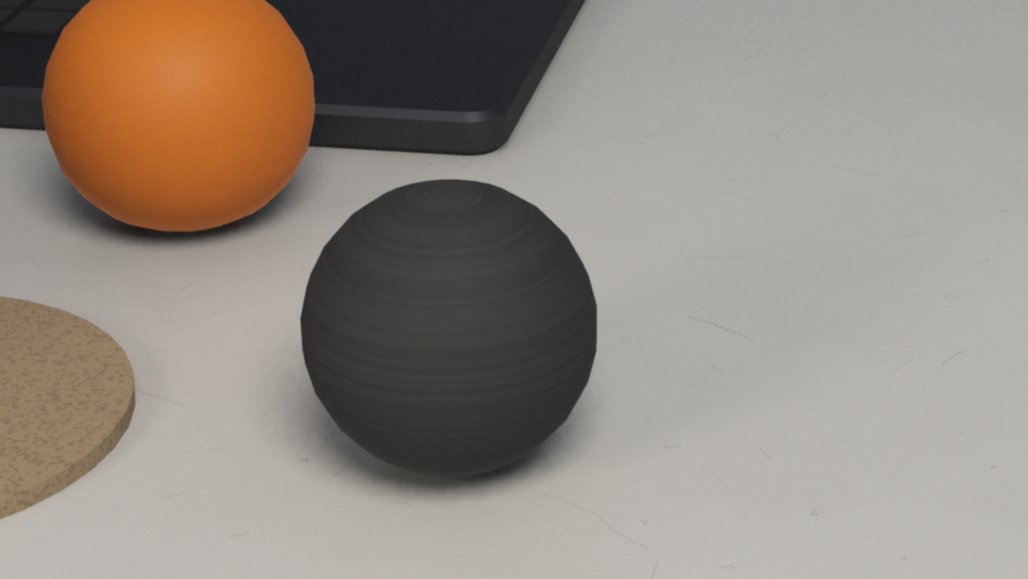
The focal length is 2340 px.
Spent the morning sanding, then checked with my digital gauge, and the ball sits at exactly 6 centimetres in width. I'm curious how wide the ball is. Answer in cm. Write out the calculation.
Real span = 6.0 cm (your figure)
No estimate is needed, so the answer is 6.0 cm.
